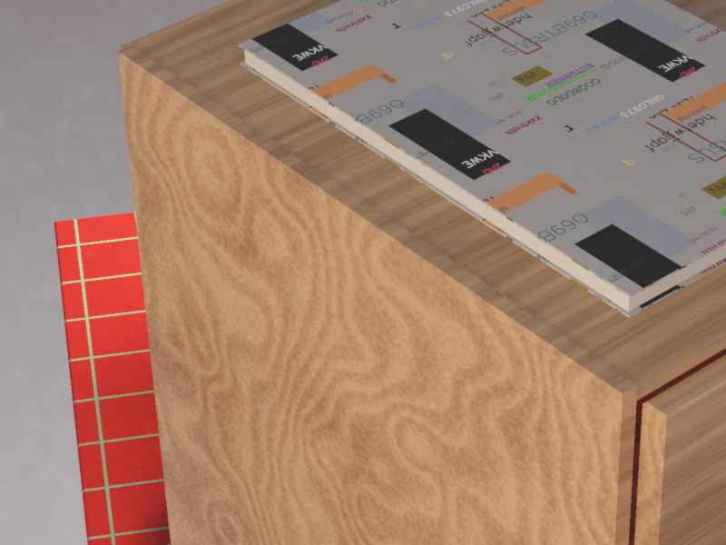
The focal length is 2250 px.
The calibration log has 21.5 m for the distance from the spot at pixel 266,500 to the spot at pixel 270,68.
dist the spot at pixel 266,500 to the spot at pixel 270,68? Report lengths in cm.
21.5 m can't be right. It looks like about 21.5 centimetres.
